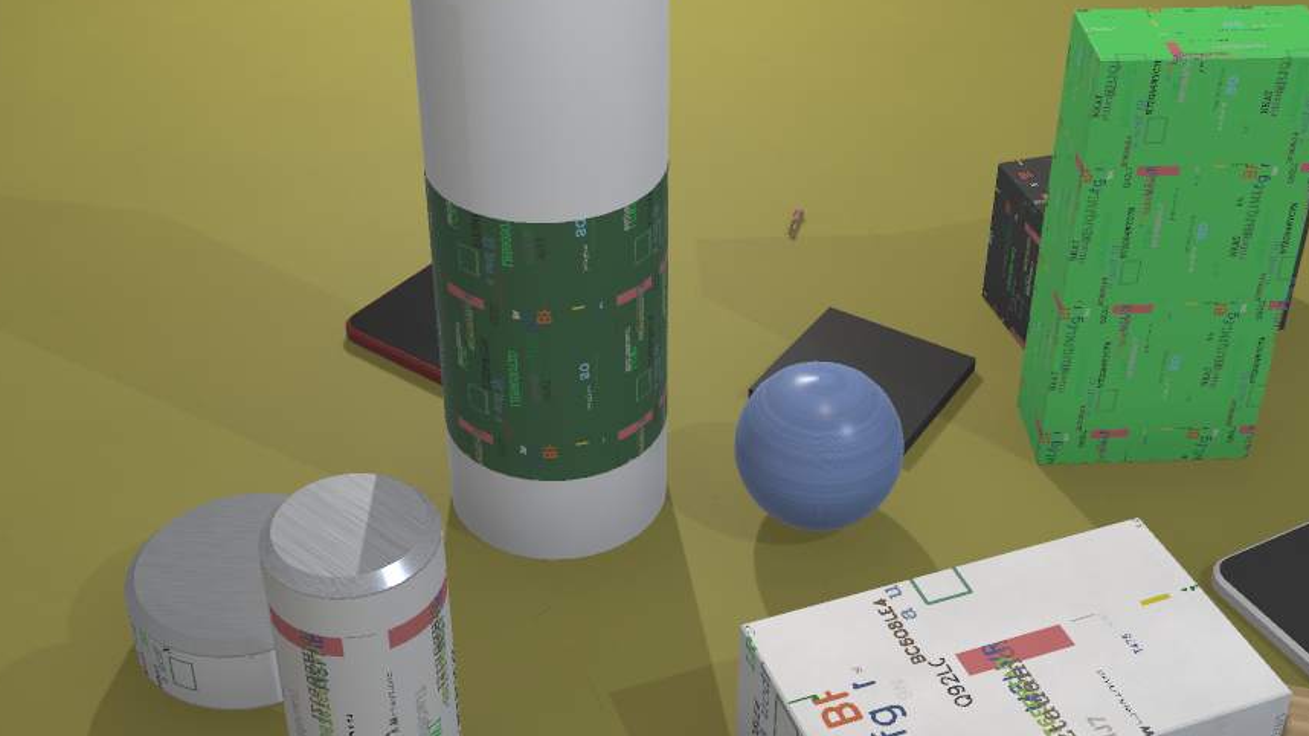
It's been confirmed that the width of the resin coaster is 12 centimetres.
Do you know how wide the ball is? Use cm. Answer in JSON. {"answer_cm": 6.4}
